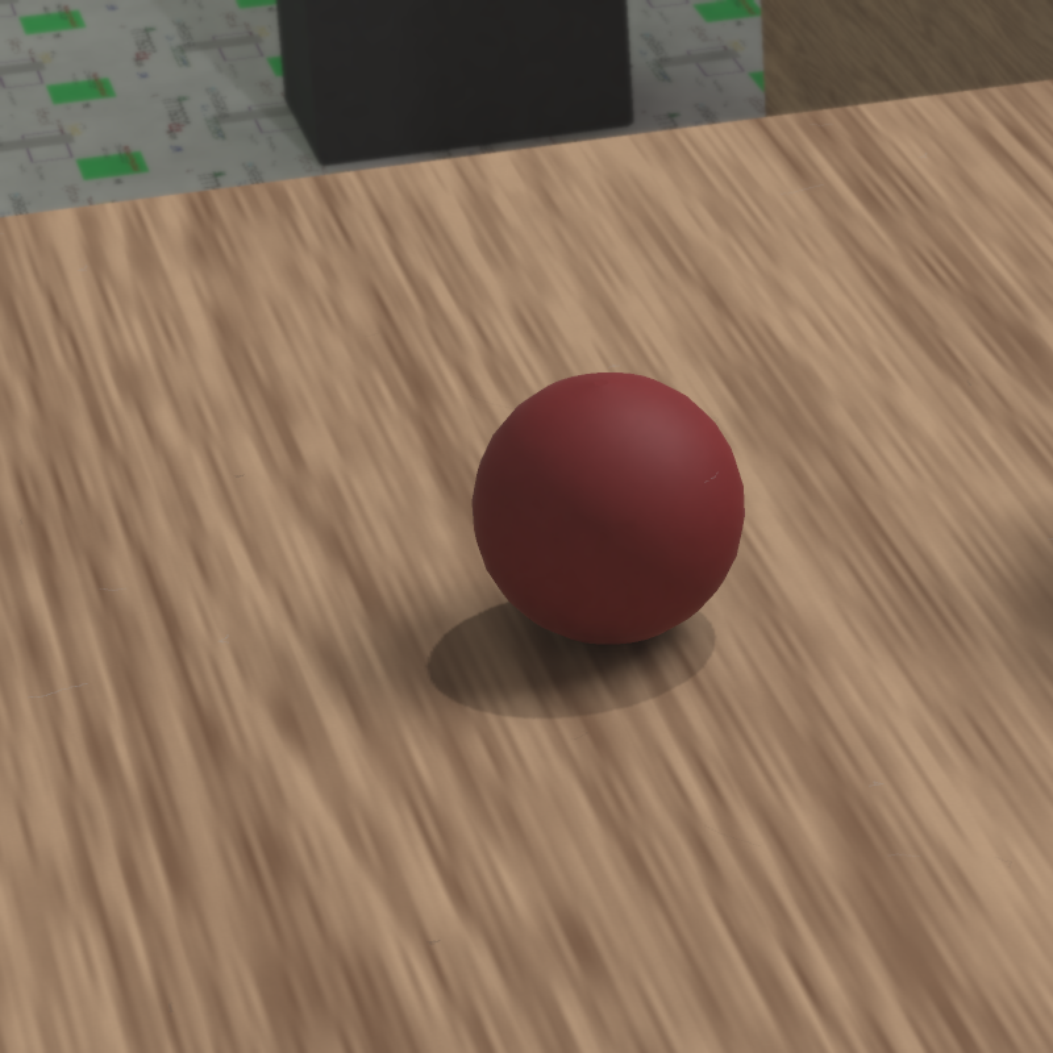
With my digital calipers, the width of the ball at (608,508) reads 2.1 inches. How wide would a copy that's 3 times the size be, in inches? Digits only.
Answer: 6.3
